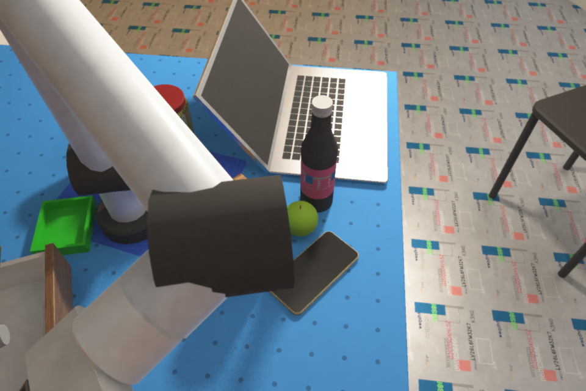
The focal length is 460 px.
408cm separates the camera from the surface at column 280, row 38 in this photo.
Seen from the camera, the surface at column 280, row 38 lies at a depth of 408cm.
